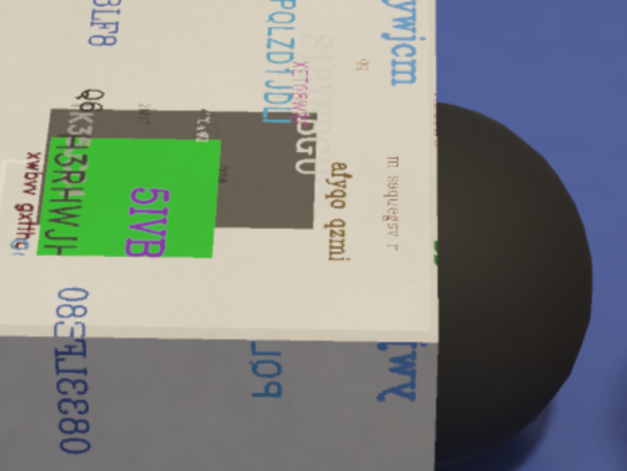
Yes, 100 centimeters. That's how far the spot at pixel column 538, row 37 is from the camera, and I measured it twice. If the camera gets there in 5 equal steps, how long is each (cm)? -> 20
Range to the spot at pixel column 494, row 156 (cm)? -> 82.1
